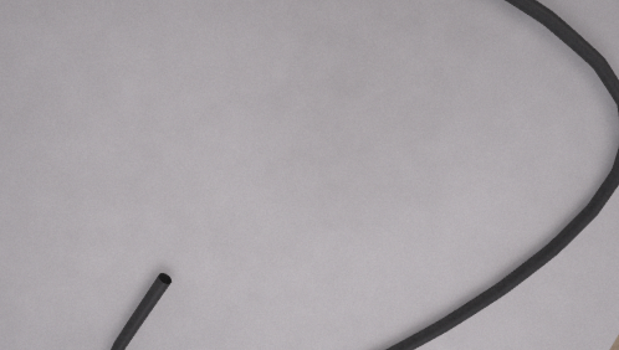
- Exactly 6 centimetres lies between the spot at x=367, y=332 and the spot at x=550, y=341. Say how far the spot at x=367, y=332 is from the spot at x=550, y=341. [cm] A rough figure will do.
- 6 centimetres
